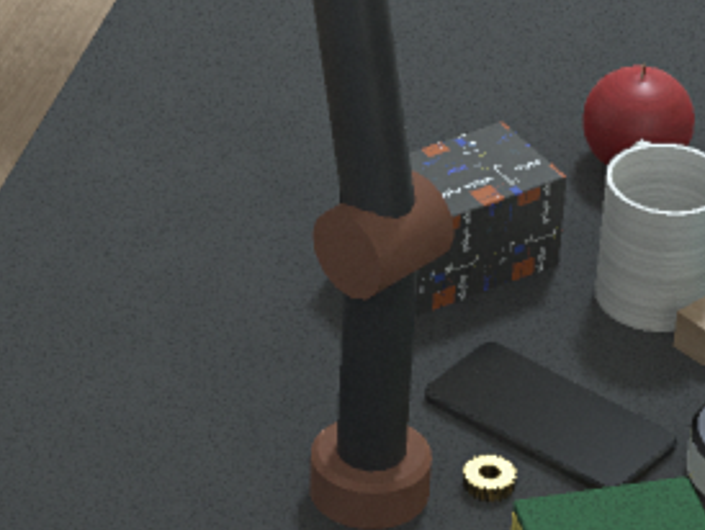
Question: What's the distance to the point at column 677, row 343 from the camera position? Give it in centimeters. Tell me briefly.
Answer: The camera is 228 centimeters from the point at column 677, row 343.

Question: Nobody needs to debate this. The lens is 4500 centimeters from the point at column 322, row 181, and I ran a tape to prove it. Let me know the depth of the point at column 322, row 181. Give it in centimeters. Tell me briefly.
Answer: It looks closer to 241 centimeters, so I'd double-check that 4500 centimeters.

